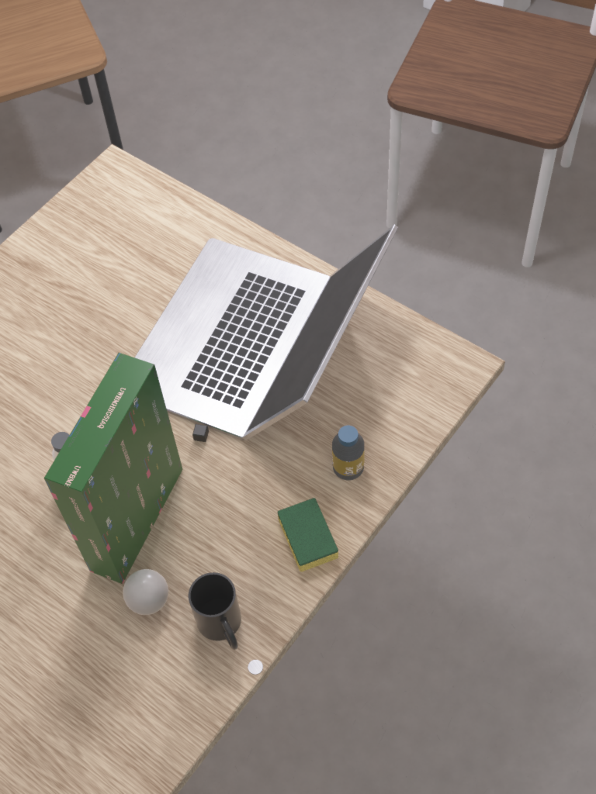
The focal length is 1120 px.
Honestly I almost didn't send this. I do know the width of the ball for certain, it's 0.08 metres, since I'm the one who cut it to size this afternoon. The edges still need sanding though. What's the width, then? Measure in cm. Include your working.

Real size = 8.0 cm (from the question)
No estimate is needed, so the answer is 8.0 cm.
